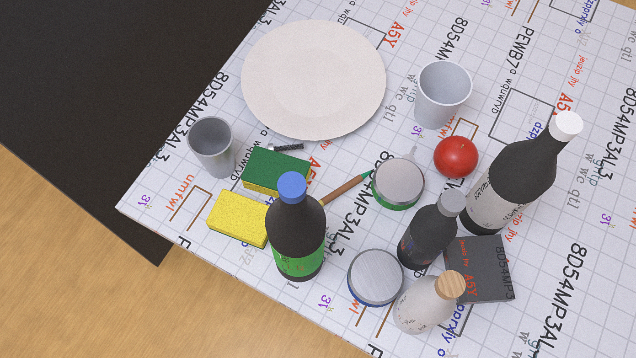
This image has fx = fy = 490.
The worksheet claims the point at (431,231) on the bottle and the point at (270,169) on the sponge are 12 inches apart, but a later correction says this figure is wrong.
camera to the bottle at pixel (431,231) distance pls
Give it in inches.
The camera is 24.5 inches from the bottle at pixel (431,231).
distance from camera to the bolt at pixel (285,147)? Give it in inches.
The camera is 32.9 inches from the bolt at pixel (285,147).
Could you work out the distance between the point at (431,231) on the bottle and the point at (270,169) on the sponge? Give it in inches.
That's roughly 11.4 inches.
